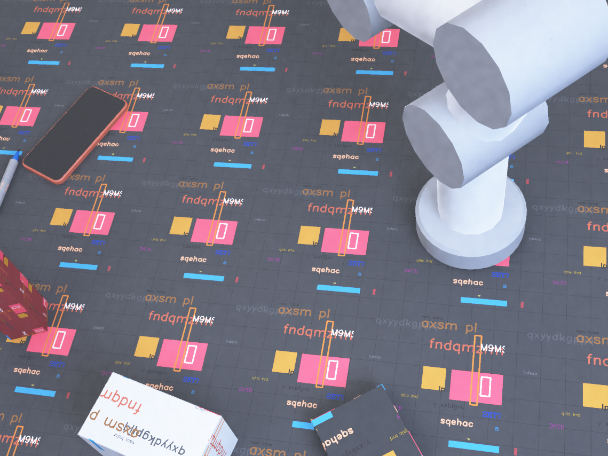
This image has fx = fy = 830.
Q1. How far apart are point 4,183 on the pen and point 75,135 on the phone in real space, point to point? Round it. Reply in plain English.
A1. Close to 11cm.

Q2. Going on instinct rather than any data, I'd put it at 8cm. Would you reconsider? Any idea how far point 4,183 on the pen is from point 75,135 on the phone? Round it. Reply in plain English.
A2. Straight line: 11cm.

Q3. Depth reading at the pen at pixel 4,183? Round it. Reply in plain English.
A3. Estimated at 104cm.

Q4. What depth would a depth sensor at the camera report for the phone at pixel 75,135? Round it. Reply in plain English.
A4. Estimated at 107cm.

